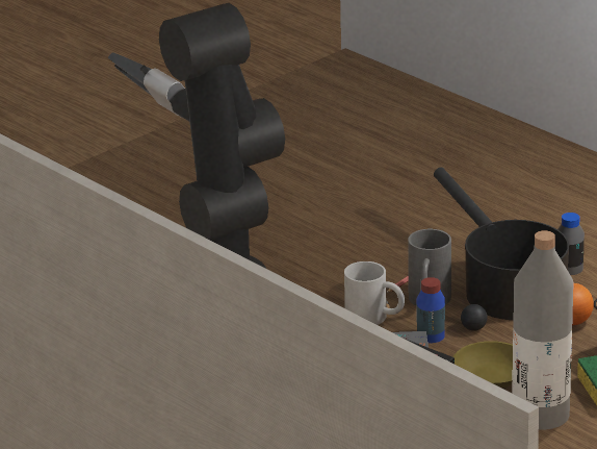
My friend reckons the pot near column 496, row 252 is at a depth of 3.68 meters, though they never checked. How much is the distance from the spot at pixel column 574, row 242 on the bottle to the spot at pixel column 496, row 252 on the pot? Approximately 0.13 meters.
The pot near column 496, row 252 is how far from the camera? Approximately 4.24 meters.
